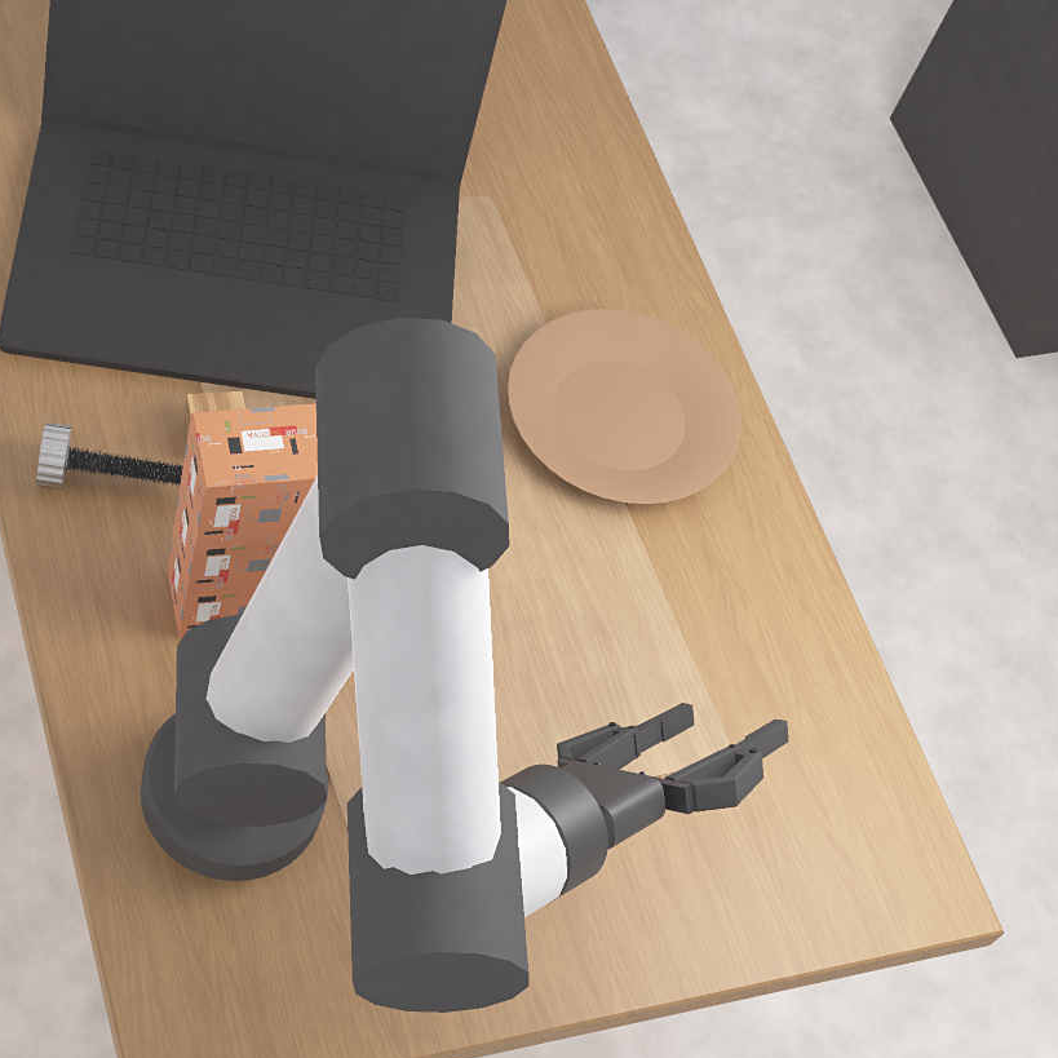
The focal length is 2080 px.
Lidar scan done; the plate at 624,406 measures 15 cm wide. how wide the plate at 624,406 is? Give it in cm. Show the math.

True size = 15.0 cm (given)
There's nothing to calculate: the width is 15.0 cm.
